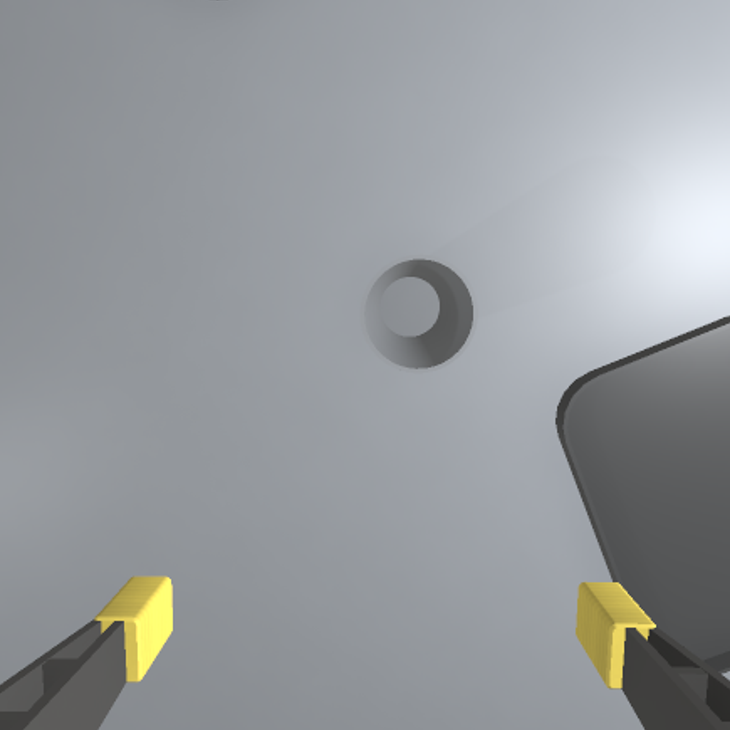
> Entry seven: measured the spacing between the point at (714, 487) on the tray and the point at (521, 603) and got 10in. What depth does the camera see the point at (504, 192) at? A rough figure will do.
Depth: 25in.
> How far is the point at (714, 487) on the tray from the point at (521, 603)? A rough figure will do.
The stated value is 10in.
